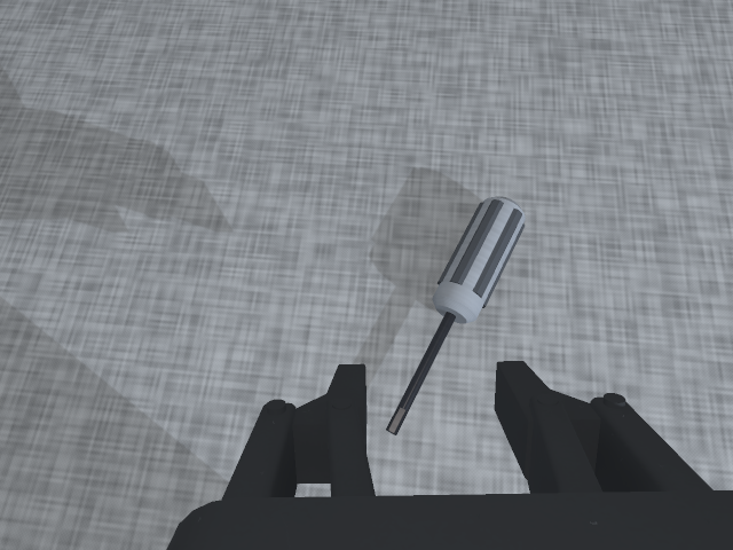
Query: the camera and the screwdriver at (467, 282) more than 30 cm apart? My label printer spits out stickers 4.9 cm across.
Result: no
